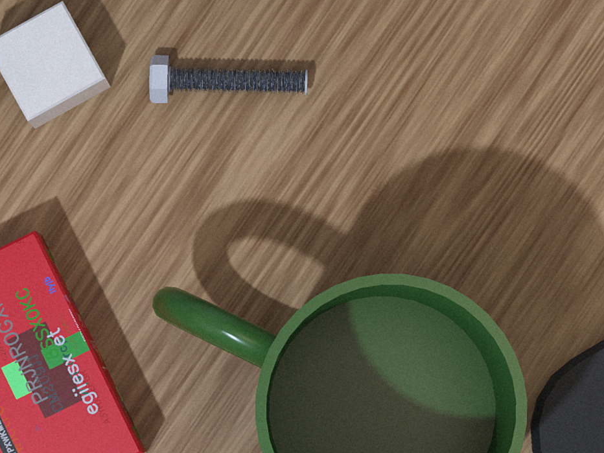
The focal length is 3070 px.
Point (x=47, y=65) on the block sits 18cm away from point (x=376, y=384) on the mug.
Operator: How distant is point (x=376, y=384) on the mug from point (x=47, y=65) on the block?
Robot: 18cm
